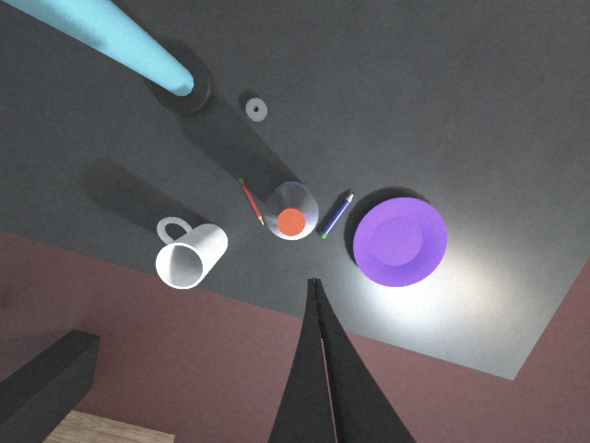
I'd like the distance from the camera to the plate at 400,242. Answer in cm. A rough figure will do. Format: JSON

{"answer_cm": 44}

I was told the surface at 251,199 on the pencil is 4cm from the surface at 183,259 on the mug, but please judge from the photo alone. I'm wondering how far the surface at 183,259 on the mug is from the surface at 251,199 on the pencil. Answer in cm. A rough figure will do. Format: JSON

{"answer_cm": 14}

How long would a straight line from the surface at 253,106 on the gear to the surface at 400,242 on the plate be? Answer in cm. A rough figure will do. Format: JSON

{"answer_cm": 34}

